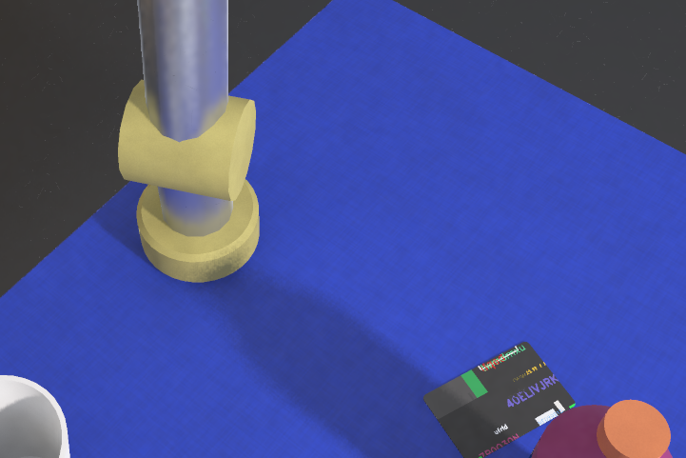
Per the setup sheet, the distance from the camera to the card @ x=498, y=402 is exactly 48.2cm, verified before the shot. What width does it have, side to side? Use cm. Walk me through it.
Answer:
Distance from the camera ≈ 48.2 cm (as stated)
Endpoints: (479, 366), (519, 436)
Apparent span = √((519 - 479)² + (436 - 366)²) = 81 px
Focal length ≈ 970 px
True span = distance from the camera · apparent span / focal length = 48.2 · 81 / 970 = 4.0 cm
